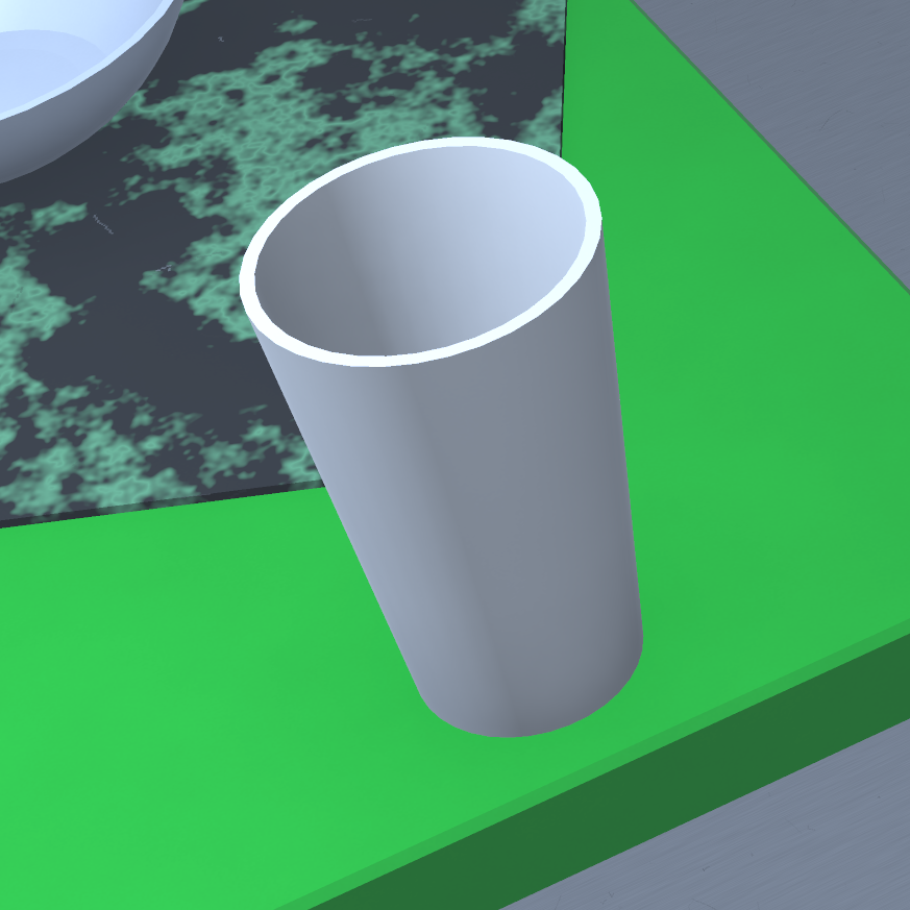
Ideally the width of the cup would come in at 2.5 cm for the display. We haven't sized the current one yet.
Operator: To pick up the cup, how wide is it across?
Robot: 6.1 cm
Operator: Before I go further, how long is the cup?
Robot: It's 12.2 cm long.
